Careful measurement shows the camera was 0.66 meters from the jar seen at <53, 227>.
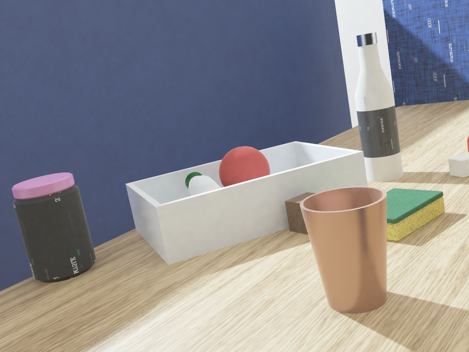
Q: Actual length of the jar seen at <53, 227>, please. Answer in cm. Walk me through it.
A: Depth = 66.0 cm (as stated)
Edge pixels: (40, 176), (66, 279)
Span in pixels = √((66 − 40)² + (279 − 176)²) = 106 px
Focal length ≈ 550 px
Actual span = depth × span in pixels / focal length = 66.0 × 106 / 550 = 12.7 cm
